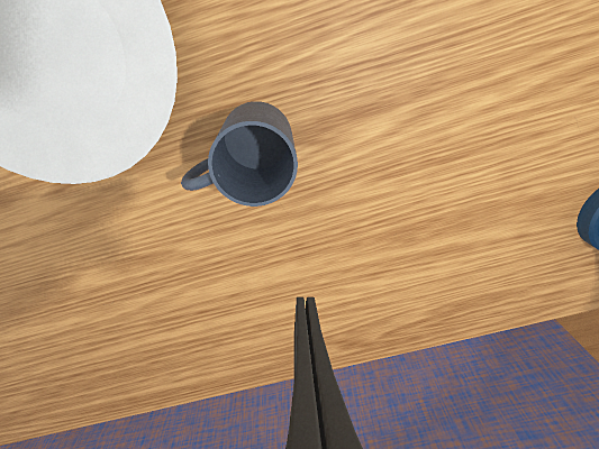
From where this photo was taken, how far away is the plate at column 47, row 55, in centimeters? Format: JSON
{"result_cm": 29.7}

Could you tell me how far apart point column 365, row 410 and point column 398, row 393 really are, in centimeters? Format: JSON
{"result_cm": 6.4}

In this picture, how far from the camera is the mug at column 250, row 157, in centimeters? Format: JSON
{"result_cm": 35.4}

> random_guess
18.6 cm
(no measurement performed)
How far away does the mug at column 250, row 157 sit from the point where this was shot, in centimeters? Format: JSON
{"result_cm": 35.4}

